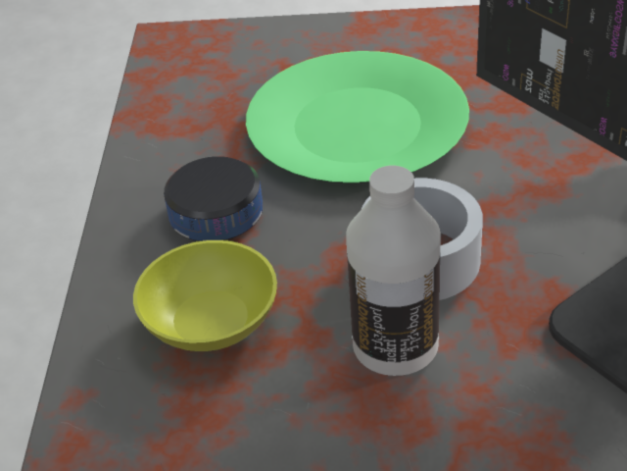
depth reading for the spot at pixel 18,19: 2715 mm
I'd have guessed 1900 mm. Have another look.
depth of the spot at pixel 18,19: 2715 mm
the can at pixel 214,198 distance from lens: 908 mm
